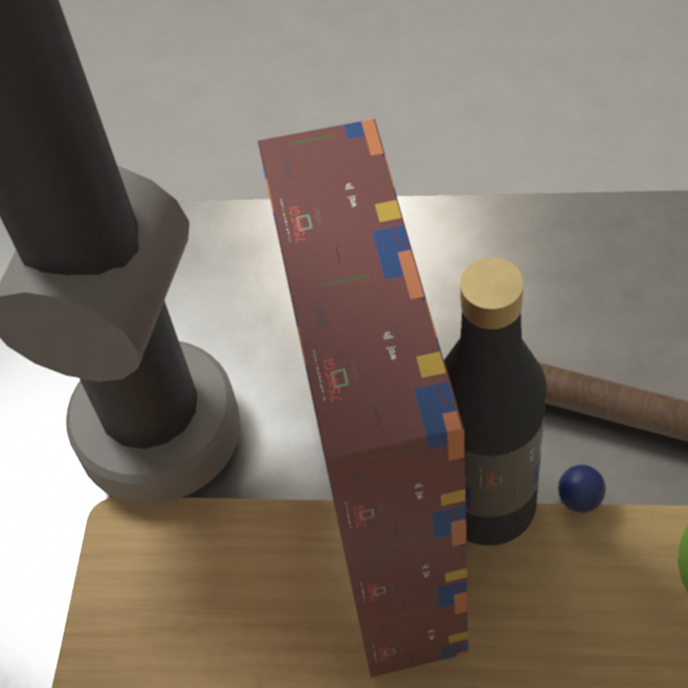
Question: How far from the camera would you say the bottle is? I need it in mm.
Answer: 651 mm

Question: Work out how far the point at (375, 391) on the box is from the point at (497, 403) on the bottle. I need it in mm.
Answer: 131 mm

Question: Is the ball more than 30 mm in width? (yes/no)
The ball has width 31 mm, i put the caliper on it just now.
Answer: Yes

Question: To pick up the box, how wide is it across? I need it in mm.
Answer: 62 mm

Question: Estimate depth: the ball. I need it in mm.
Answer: 822 mm

